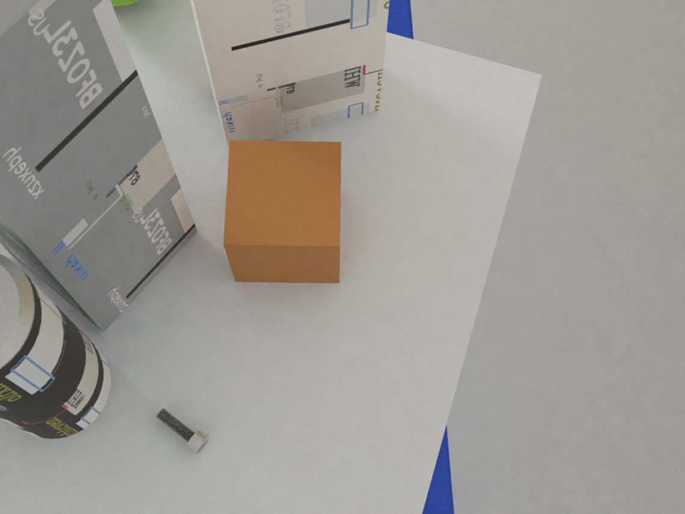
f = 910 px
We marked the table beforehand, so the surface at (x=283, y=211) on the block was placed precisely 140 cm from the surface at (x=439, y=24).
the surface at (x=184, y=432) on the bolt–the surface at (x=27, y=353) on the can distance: 16.1 cm
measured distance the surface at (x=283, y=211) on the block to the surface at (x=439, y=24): 140 cm
